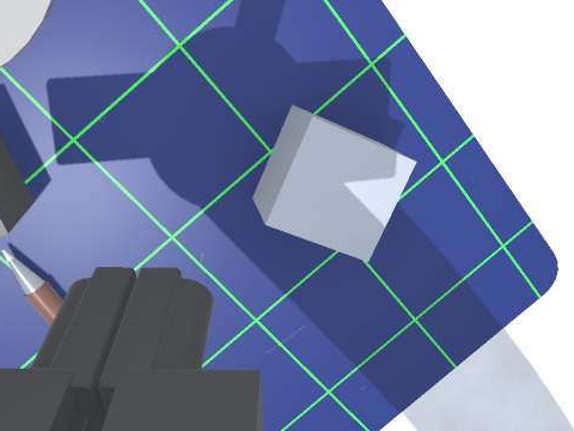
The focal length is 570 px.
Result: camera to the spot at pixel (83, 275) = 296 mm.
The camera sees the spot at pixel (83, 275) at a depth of 296 mm.
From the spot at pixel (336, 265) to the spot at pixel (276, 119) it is 89 mm.
